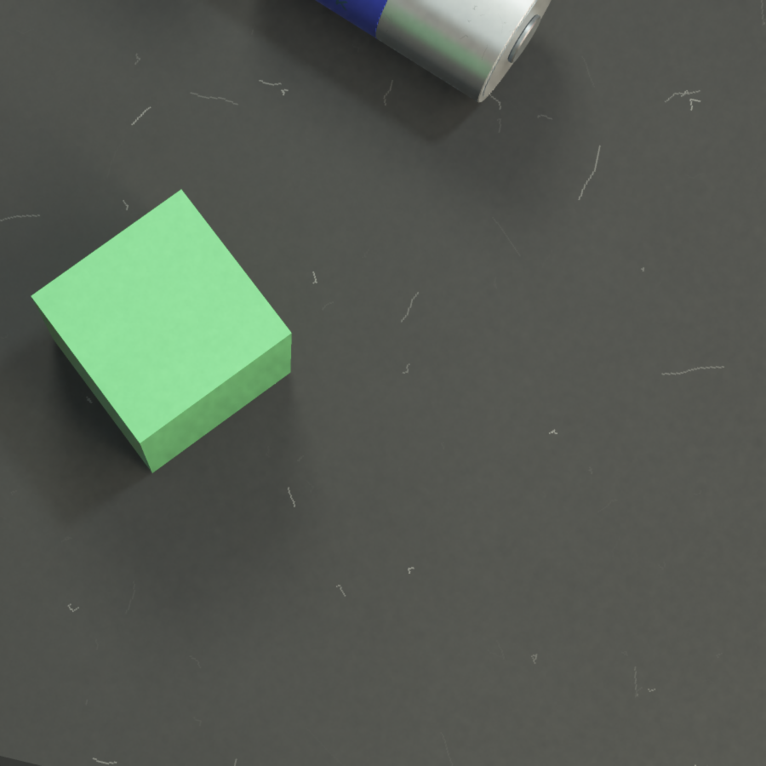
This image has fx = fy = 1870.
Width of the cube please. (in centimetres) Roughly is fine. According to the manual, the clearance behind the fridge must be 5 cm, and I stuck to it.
4 cm
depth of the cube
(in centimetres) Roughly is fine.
37 cm
